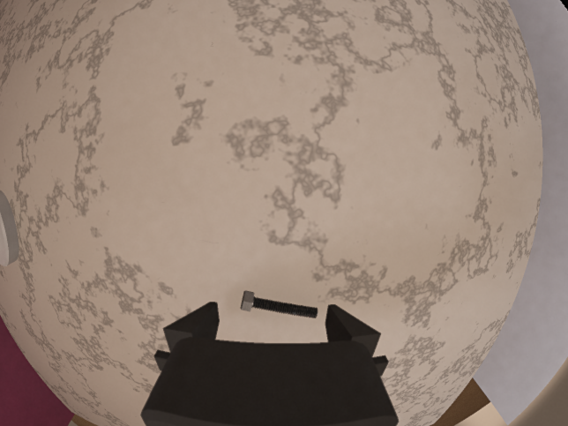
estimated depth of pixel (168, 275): 0.135 m
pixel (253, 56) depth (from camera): 0.108 m
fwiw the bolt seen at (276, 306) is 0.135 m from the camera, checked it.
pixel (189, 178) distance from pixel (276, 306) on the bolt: 0.095 m
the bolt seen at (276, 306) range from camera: 0.135 m
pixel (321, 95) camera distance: 0.116 m
